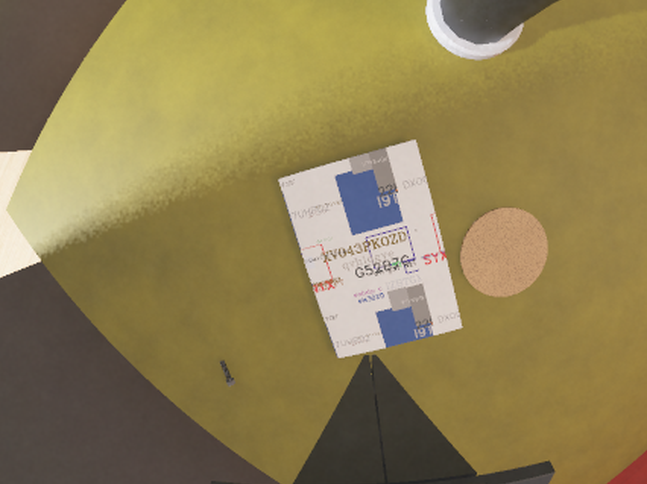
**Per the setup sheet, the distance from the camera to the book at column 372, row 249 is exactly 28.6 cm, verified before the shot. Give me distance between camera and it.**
28.6 cm

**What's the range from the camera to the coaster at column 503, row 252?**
28.1 cm

